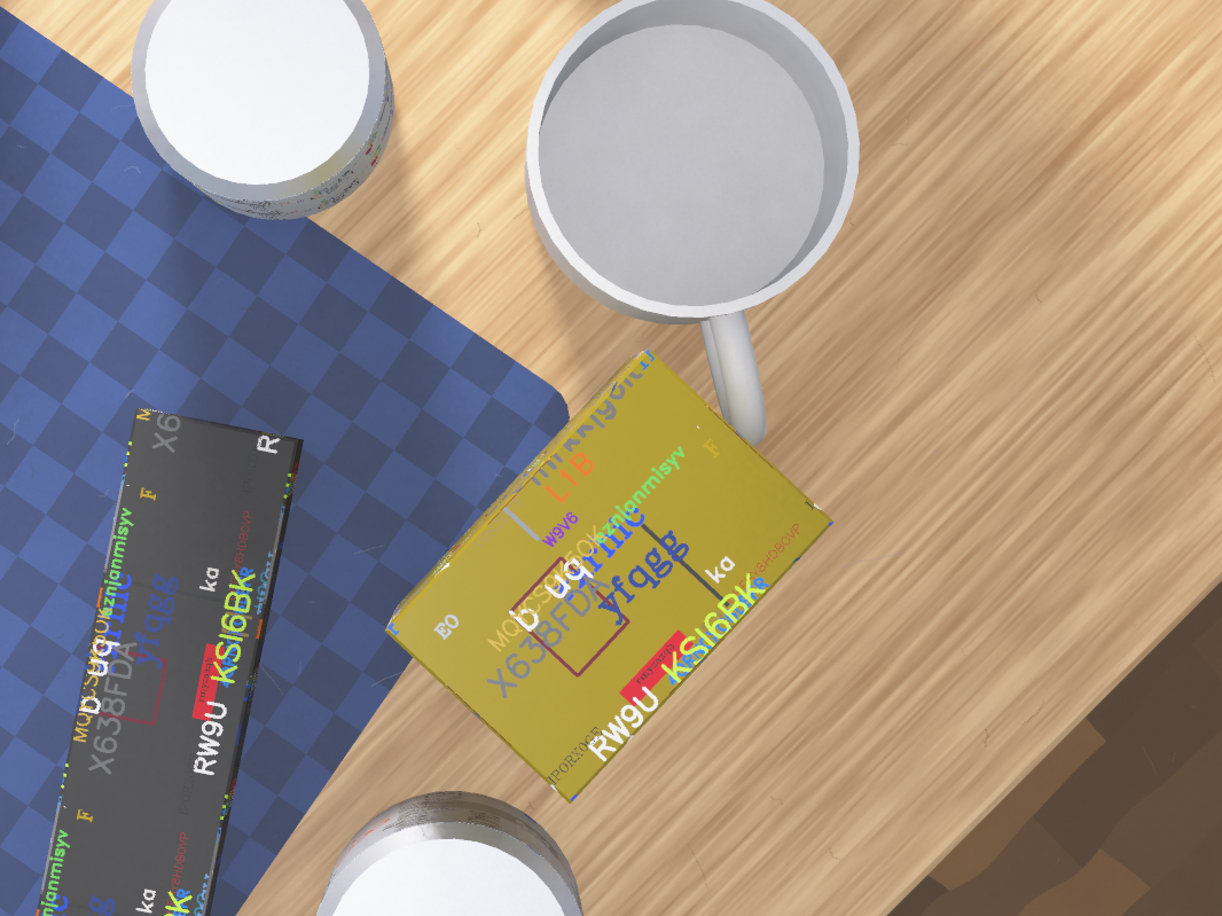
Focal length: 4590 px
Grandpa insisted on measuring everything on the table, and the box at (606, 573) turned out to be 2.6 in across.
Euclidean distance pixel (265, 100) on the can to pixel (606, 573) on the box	6.2 in
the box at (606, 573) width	2.6 in
